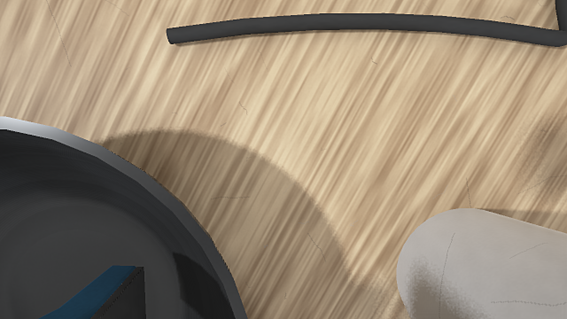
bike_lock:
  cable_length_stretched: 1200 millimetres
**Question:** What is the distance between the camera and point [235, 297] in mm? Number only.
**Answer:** 82

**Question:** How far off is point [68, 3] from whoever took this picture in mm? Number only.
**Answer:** 111

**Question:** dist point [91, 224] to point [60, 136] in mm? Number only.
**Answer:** 51

